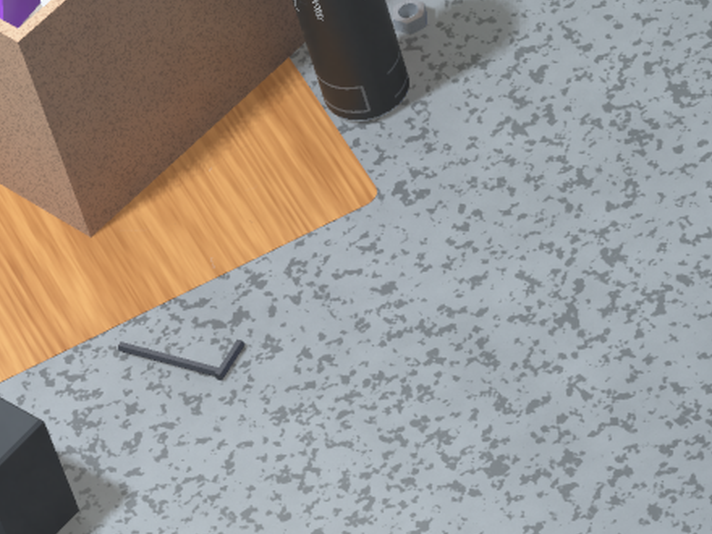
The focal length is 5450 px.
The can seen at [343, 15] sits 3.2 m from the camera.
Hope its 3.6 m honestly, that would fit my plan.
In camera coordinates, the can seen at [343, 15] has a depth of 3.2 m.
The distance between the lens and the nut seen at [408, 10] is 3.3 m.
